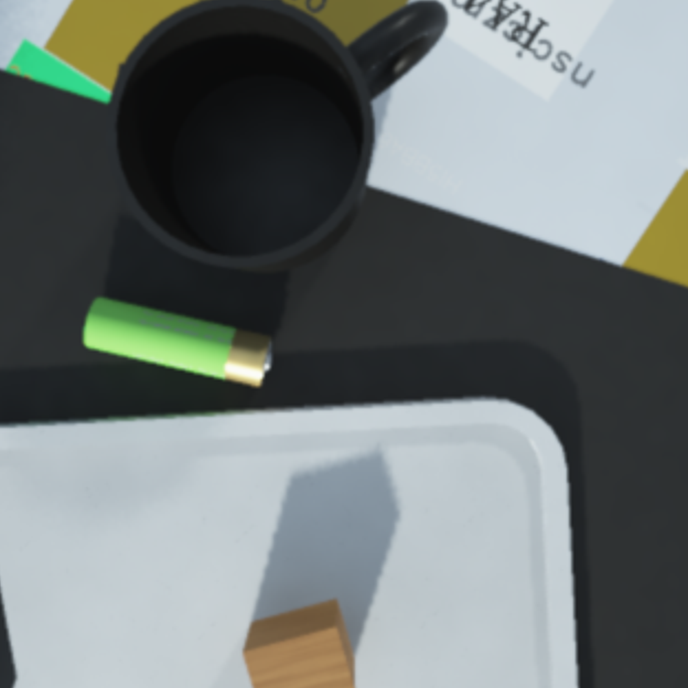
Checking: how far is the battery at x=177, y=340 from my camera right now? 32.3 cm.
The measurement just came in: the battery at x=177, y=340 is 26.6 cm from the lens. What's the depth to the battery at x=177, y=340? 26.6 cm.
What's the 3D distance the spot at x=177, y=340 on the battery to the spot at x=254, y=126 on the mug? 6.8 cm.
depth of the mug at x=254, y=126 27.4 cm.
